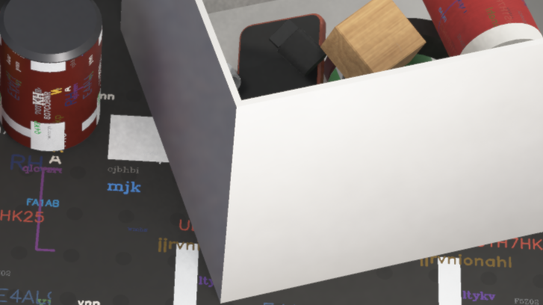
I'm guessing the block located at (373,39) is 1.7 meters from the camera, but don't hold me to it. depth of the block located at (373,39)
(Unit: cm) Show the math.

Actual size ≈ 6.1 cm
Endpoints: (339, 70), (405, 17)
Apparent size = sqrt((405 - 339)^2 + (70 - 17)^2) = 85 px
Focal length ≈ 3020 px
Distance from the camera = focal length * actual size / apparent size = 3020 * 6.1 / 85 = 216.7 cm
